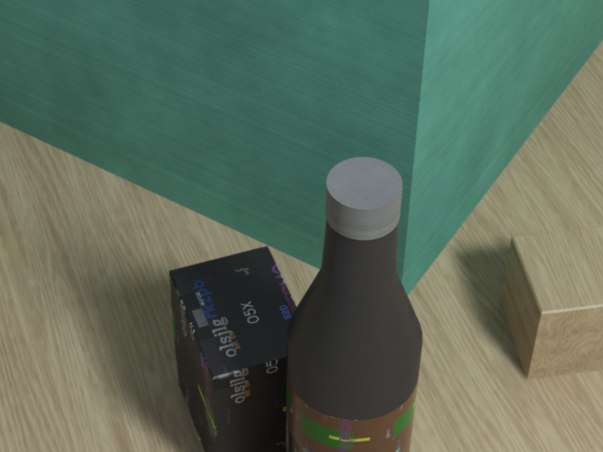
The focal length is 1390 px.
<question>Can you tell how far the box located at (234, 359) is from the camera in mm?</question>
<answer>663mm.</answer>
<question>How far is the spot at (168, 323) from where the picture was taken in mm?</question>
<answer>799mm.</answer>
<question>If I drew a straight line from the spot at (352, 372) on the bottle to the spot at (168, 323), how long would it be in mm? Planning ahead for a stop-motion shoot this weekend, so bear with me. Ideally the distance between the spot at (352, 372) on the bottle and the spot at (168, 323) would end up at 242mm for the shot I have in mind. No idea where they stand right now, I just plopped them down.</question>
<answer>230mm.</answer>
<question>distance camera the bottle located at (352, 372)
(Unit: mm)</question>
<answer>592mm.</answer>
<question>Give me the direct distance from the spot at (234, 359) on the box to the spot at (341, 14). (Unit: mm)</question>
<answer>178mm.</answer>
